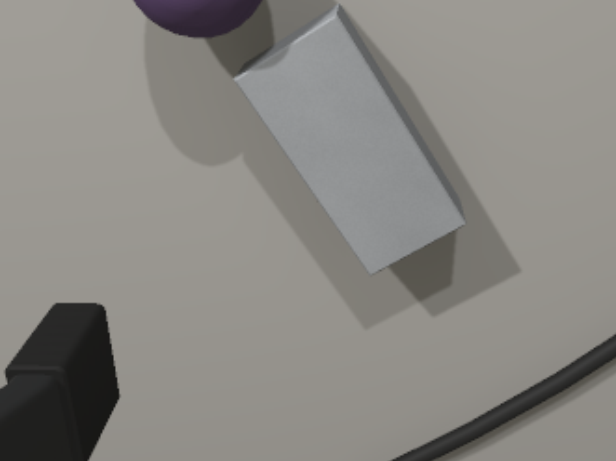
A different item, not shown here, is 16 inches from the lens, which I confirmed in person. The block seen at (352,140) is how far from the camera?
9 inches.
